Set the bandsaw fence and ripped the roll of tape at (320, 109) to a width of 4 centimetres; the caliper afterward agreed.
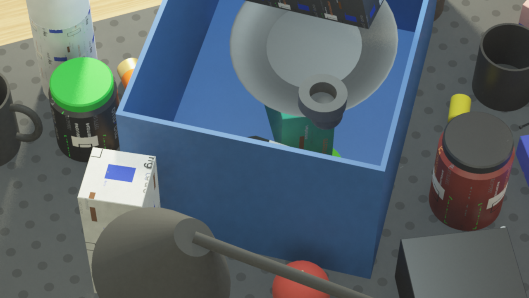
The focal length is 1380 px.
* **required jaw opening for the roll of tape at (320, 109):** 4 centimetres
